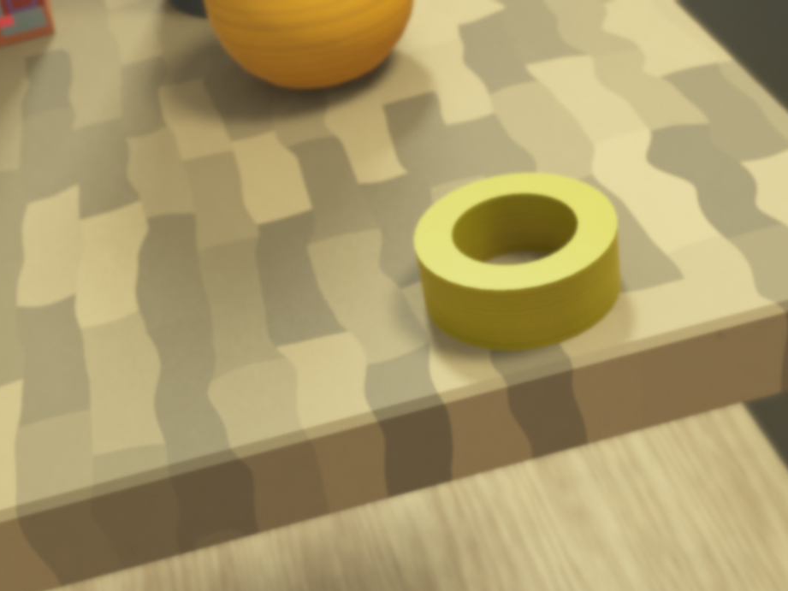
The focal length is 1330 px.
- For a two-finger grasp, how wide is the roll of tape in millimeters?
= 49
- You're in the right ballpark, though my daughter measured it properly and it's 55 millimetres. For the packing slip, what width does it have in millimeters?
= 55
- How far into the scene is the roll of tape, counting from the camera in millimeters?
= 356
